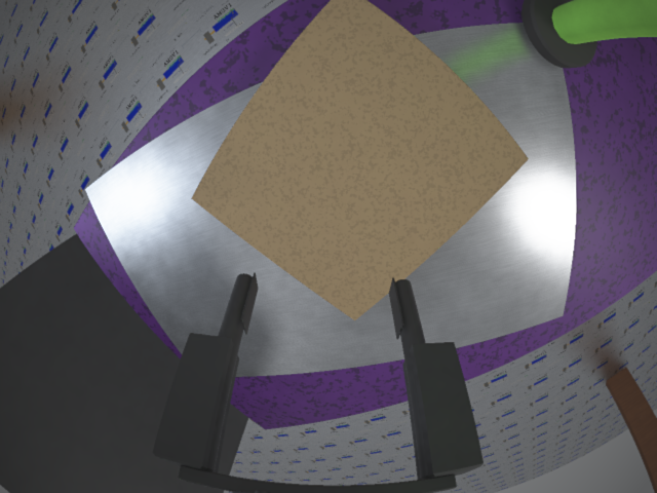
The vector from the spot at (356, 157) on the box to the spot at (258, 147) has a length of 0.087 m.
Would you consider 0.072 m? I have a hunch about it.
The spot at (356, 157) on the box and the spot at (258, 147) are 0.087 m apart.
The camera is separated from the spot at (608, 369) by 1.216 m.
